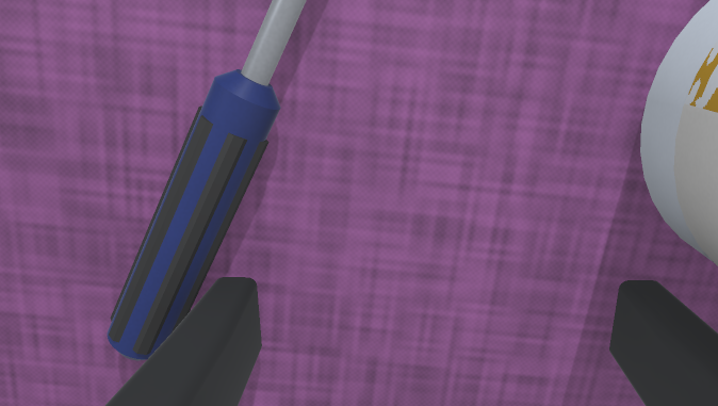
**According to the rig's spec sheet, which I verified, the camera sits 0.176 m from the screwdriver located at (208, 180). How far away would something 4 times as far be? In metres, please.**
0.704 m.

